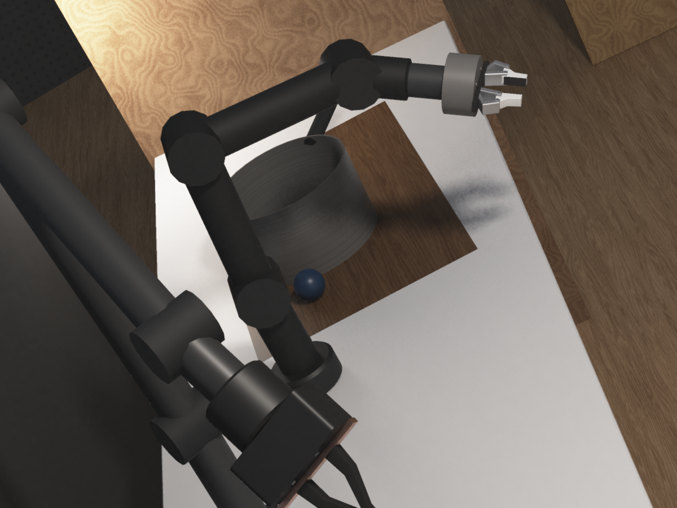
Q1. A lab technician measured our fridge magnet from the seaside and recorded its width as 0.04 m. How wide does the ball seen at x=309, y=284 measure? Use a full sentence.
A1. The width across the ball seen at x=309, y=284 works out to 0.04 m.

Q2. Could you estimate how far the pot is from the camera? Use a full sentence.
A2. The camera sees the pot at a depth of 2.46 m.

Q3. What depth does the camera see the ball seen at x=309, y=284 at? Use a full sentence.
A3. The ball seen at x=309, y=284 has a depth from the camera of 2.43 m.

